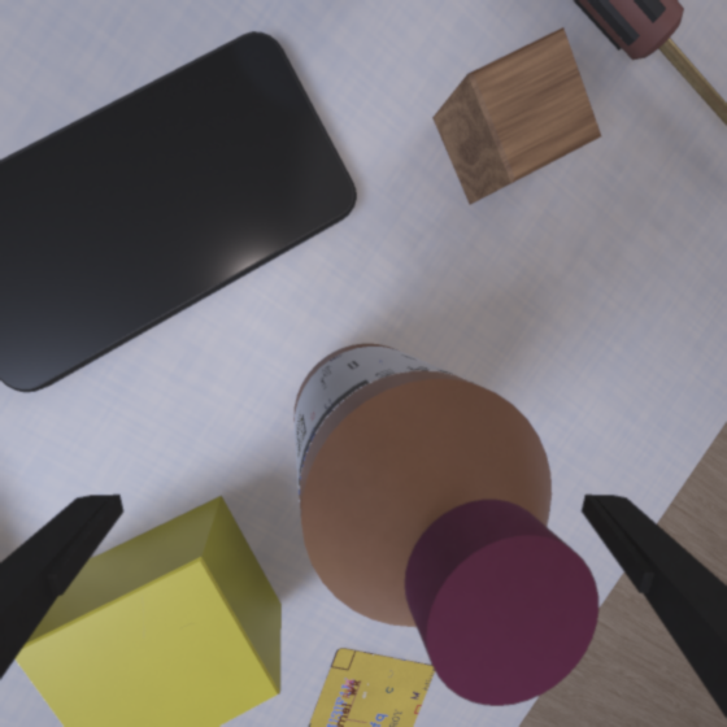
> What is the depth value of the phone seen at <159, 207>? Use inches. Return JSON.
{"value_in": 6.6}
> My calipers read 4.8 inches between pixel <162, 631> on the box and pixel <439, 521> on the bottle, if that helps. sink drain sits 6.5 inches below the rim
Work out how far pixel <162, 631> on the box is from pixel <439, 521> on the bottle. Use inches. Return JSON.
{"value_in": 4.8}
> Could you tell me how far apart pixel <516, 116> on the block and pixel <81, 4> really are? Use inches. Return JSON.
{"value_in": 6.4}
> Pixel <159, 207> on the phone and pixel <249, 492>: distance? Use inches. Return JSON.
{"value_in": 4.9}
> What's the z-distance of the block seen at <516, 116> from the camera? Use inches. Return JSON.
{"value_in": 6.1}
